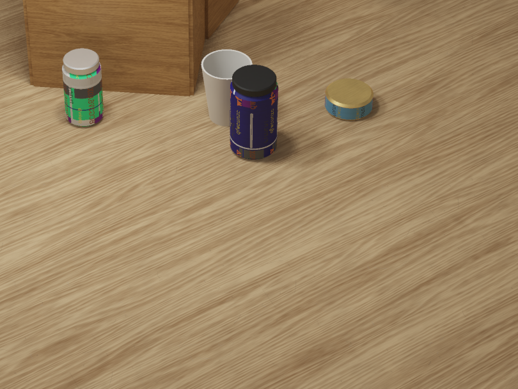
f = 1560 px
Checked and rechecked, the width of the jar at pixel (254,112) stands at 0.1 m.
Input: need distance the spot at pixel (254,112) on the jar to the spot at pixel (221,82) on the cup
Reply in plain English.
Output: From the spot at pixel (254,112) on the jar to the spot at pixel (221,82) on the cup it is 0.13 m.
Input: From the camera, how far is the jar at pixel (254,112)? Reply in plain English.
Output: Seen from the camera, the jar at pixel (254,112) lies at a depth of 3.31 m.
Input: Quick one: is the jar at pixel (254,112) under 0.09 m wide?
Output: no
